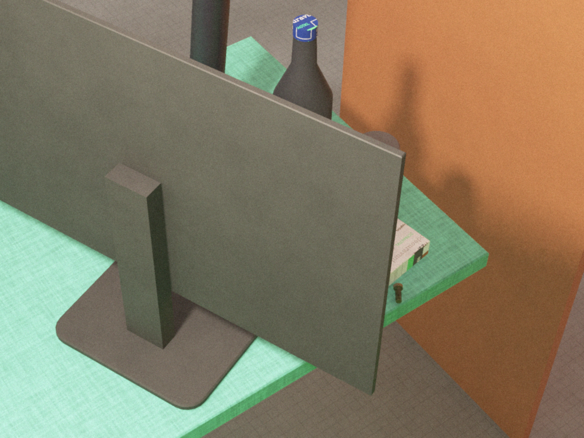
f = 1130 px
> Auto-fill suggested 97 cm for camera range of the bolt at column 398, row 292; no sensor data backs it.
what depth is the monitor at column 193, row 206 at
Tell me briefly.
Looks like 118.6 cm.
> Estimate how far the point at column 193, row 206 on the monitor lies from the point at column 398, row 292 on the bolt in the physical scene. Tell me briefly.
About 36.7 cm, straight-line.
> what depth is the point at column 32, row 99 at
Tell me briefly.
I'd say 122.5 cm.
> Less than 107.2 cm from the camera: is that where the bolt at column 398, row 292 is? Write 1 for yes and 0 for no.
0
